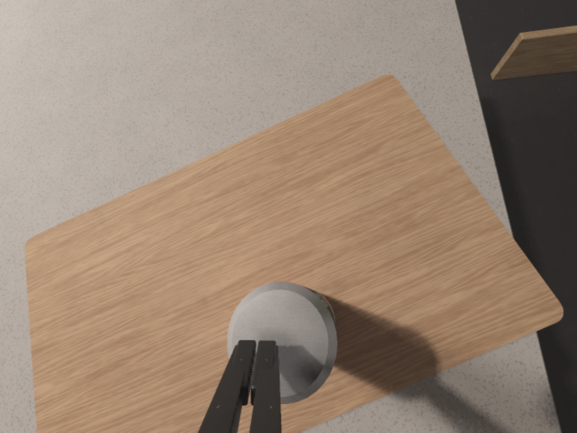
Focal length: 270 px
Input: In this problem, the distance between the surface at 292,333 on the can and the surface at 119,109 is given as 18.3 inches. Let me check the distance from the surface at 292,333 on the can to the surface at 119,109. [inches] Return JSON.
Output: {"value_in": 18.3}
